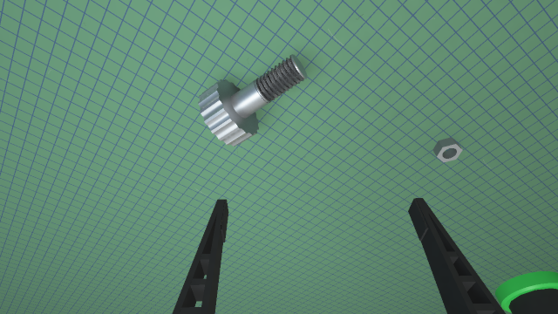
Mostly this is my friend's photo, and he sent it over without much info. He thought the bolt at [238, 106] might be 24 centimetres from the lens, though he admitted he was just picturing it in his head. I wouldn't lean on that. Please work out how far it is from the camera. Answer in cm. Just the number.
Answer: 23
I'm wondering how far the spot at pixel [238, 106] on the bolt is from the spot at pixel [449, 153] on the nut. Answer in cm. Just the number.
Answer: 20.1
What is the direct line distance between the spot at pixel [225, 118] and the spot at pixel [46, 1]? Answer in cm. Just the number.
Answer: 14.2
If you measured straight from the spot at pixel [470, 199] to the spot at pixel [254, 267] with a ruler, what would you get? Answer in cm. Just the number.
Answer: 27.5
